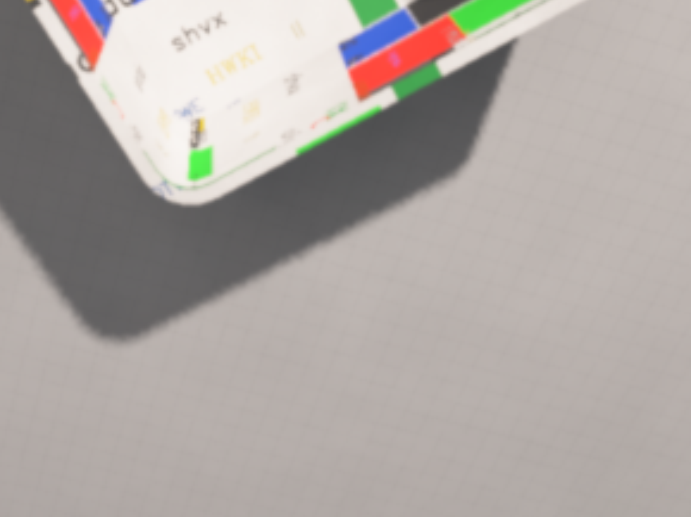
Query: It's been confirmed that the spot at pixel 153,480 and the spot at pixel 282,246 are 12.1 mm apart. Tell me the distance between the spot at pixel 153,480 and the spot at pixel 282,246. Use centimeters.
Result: Roughly 12.1 cm. The 12.1 mm figure must have the wrong number or unit.
